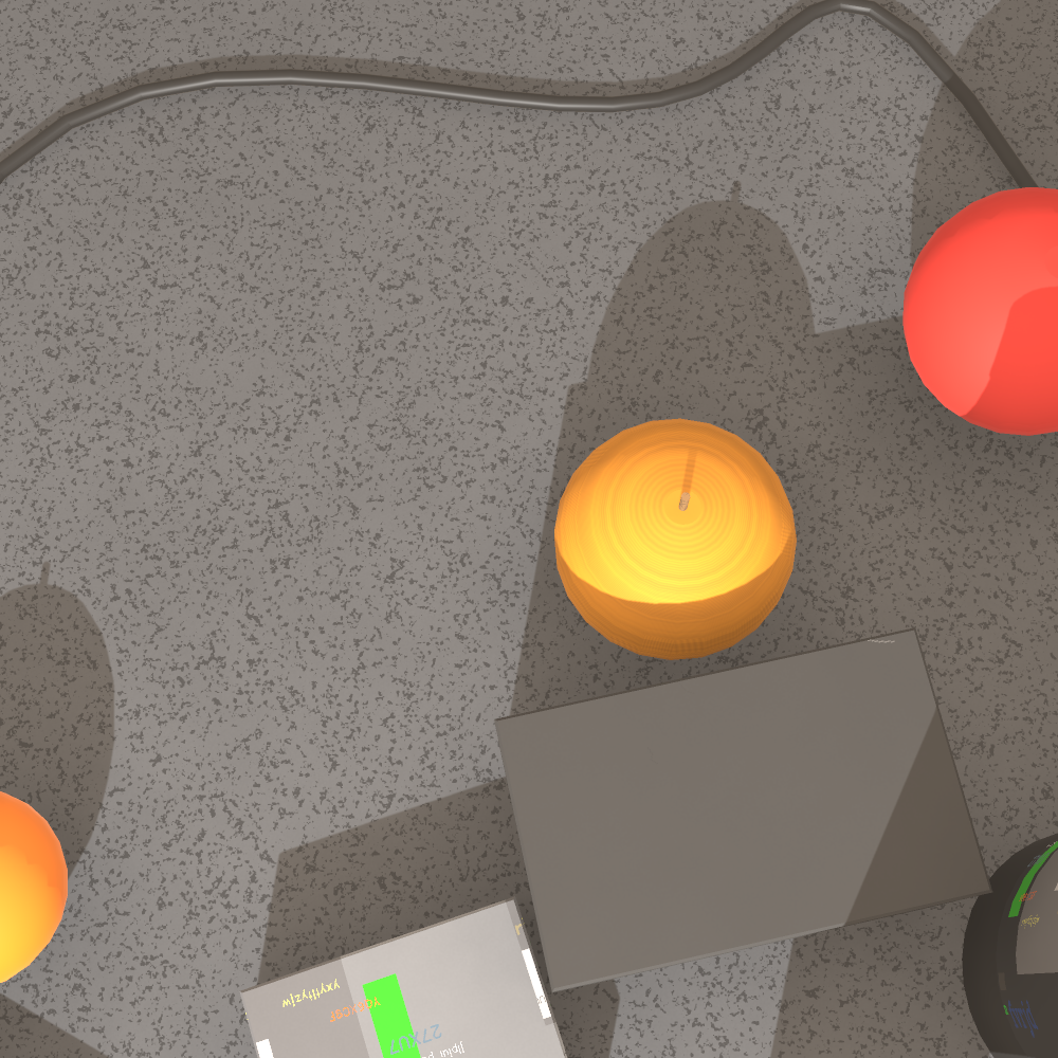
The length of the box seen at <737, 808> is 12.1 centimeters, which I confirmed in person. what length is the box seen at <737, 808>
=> 12.1 centimeters
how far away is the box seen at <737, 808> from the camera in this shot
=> 43.7 centimeters
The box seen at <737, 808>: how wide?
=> 7.4 centimeters
